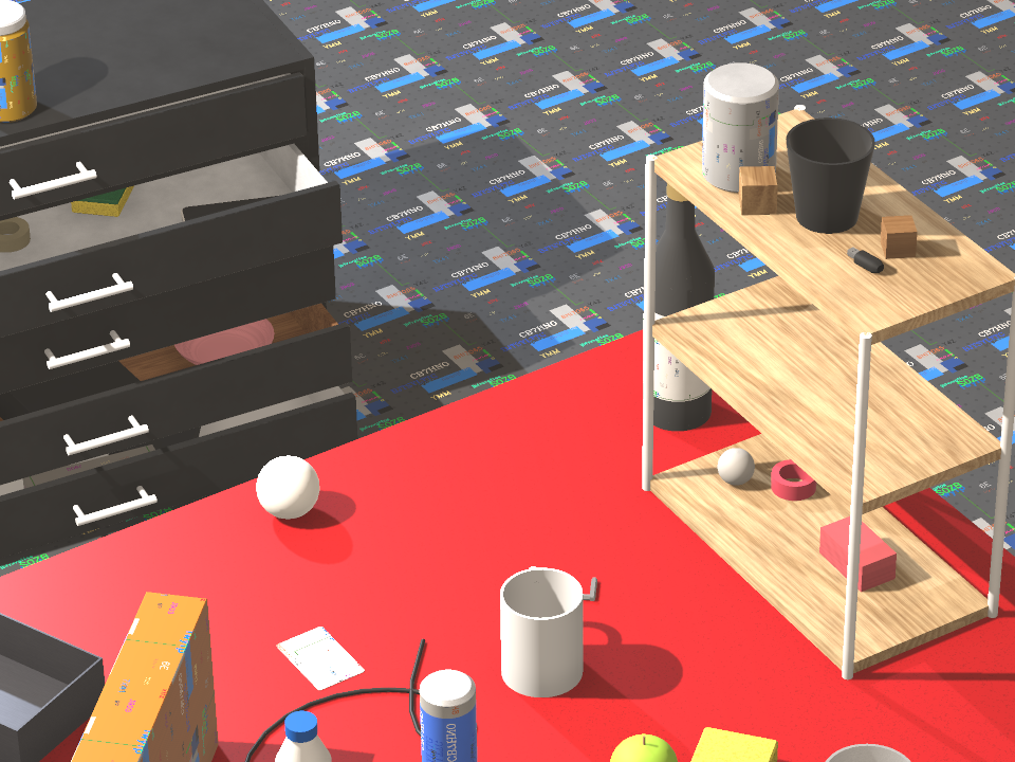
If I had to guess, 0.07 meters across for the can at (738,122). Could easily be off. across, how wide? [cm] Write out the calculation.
Depth ≈ 363.8 cm
Endpoints: (703, 126), (776, 128)
Apparent size = sqrt((776 - 703)^2 + (128 - 126)^2) = 73 px
Focal length ≈ 3700 px
Real size = depth * apparent size / focal length = 363.8 * 73 / 3700 = 7.2 cm
